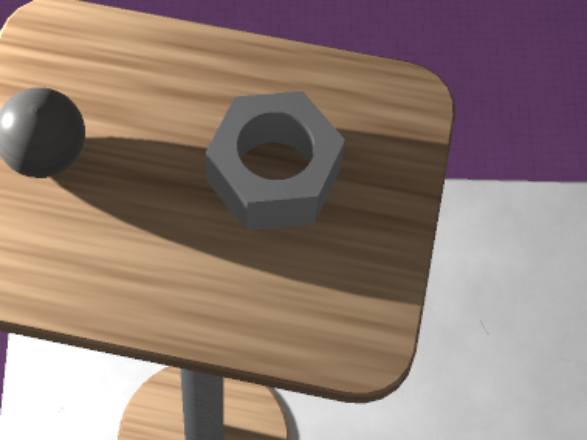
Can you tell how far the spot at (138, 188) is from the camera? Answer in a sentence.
The spot at (138, 188) sits about 47.3 centimeters away.

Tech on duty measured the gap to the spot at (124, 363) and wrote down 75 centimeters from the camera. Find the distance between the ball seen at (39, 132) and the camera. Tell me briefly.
45 centimeters.

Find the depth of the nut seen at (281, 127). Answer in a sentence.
The depth is 47.5 centimeters.

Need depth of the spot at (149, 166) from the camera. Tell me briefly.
47.8 centimeters from the camera.

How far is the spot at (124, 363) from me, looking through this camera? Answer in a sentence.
The answer is 75 centimeters.

